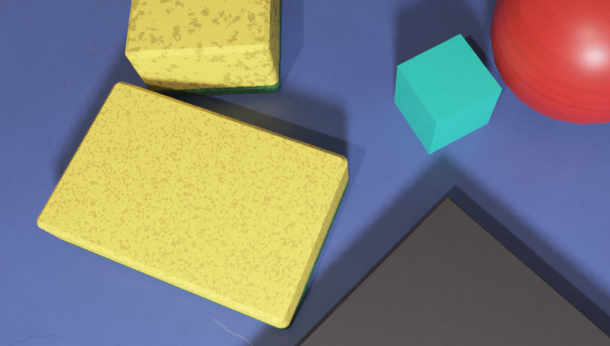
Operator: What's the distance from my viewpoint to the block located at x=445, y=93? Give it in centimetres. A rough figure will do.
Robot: 24 centimetres
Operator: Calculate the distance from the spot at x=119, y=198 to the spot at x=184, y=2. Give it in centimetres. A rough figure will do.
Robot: 9 centimetres
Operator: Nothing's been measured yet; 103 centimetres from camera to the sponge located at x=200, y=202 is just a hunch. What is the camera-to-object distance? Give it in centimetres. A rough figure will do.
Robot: 23 centimetres
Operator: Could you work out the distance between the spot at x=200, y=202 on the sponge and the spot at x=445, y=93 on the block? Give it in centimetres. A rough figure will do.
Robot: 11 centimetres
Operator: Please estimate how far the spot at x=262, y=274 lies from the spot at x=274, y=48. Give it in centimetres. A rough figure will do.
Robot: 10 centimetres
